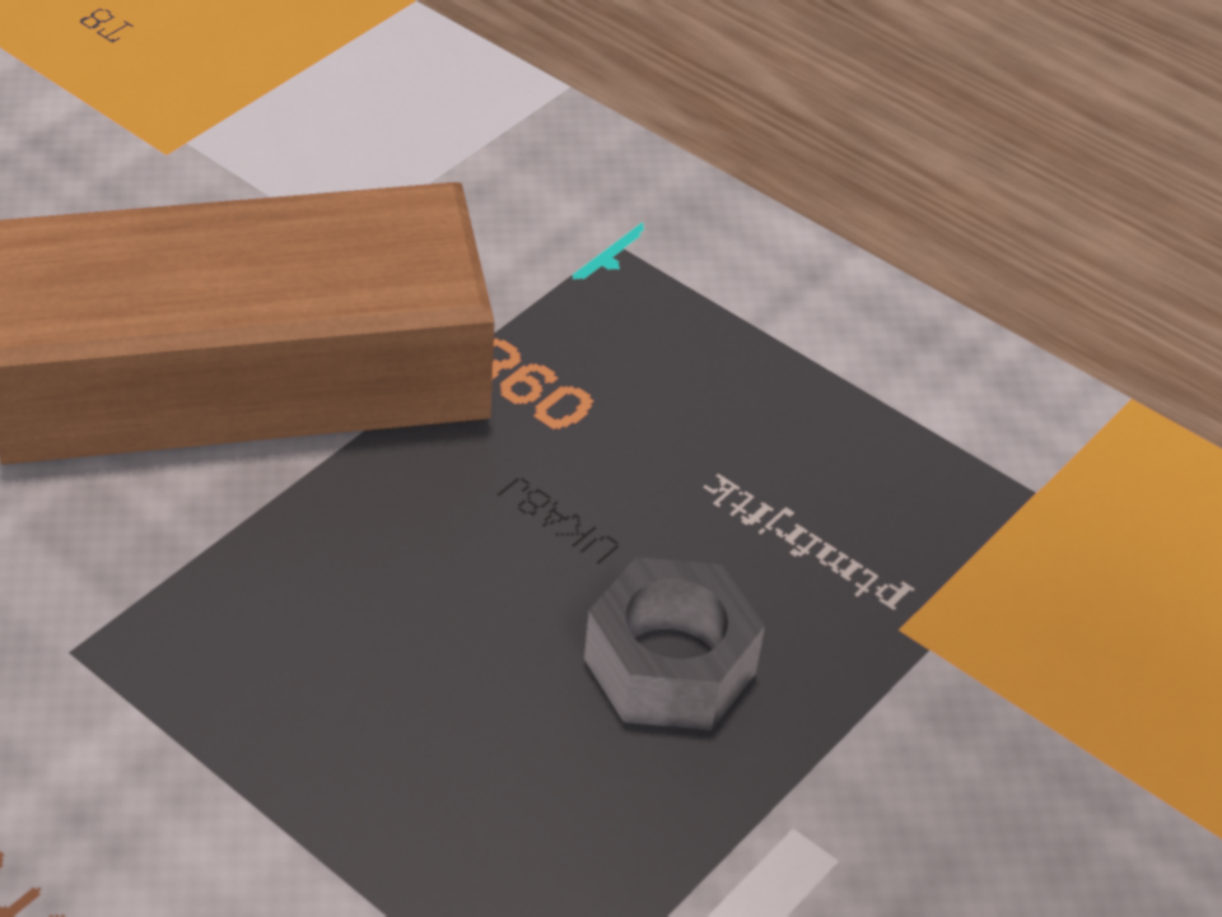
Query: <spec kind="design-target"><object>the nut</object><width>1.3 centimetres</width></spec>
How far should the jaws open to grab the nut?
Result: approximately 1.8 centimetres
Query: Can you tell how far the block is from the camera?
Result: approximately 24.5 centimetres
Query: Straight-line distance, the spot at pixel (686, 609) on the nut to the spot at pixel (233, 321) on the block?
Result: approximately 6 centimetres
